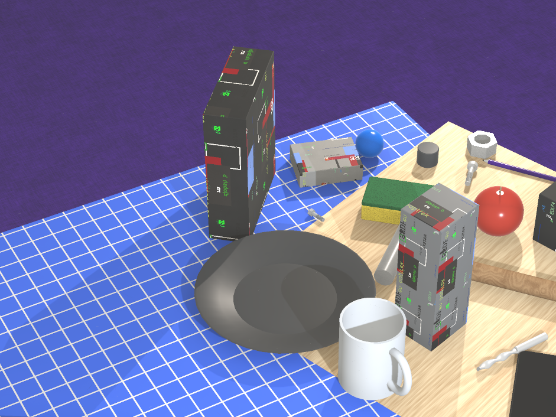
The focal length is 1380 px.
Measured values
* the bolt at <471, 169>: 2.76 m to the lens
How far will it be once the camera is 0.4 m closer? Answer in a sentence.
It works out to 2.36 m.
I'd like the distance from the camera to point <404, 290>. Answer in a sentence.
The camera is 2.36 m from point <404, 290>.
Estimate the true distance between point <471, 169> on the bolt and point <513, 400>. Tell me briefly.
0.62 m
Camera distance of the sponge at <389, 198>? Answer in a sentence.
The depth is 2.64 m.
